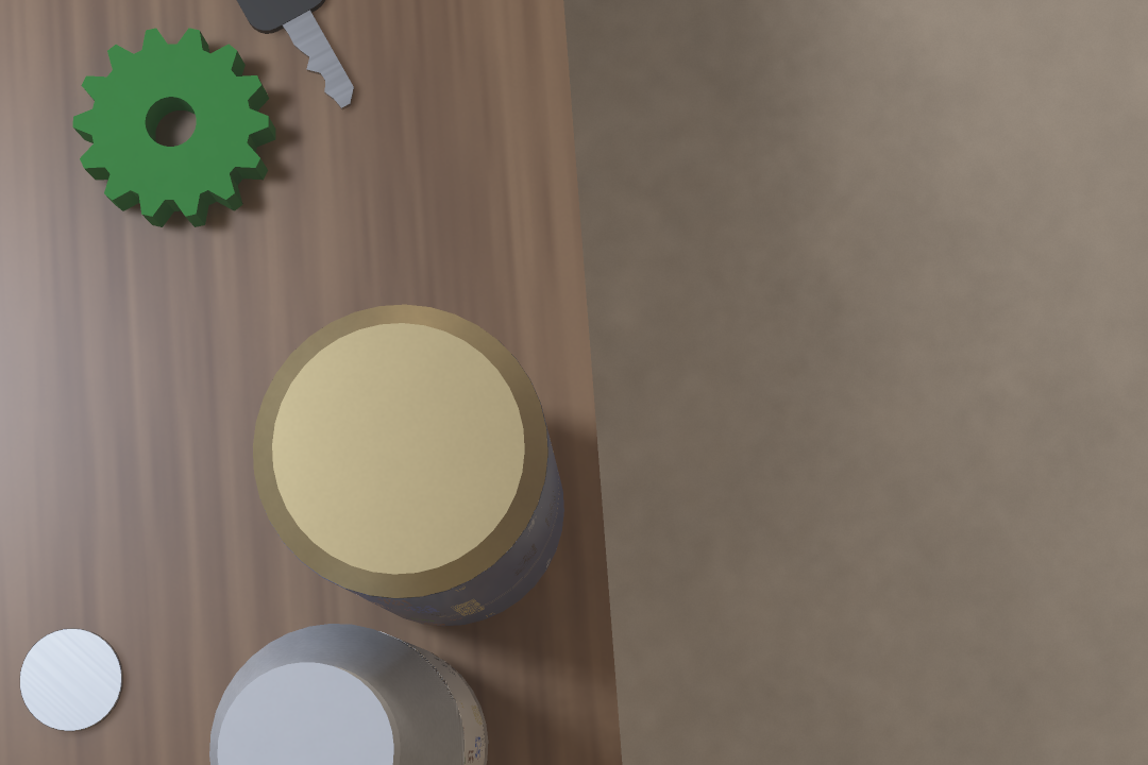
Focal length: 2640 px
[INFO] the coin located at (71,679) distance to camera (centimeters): 59.6
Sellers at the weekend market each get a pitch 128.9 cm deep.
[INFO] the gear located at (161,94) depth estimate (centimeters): 60.3
